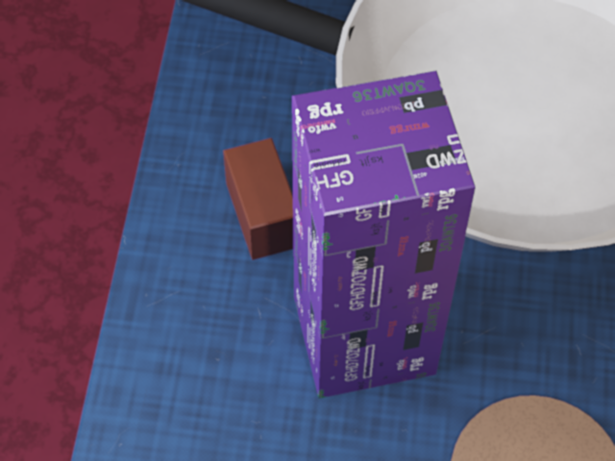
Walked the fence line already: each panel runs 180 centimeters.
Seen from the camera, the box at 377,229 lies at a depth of 58.9 centimeters.
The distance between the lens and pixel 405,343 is 70.2 centimeters.
